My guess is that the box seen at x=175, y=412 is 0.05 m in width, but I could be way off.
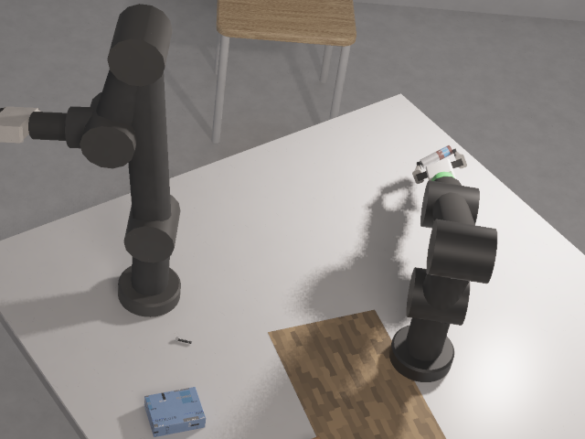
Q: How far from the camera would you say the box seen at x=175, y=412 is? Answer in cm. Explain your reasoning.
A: True size: about 9.3 cm
Edges: (148, 416), (201, 406)
Size in the image = sqrt((201 - 148)^2 + (416 - 406)^2) = 54 px
Focal length: about 1230 px
Distance = focal length * true size / size in the image = 1230 * 9.3 / 54 = 211.8 cm
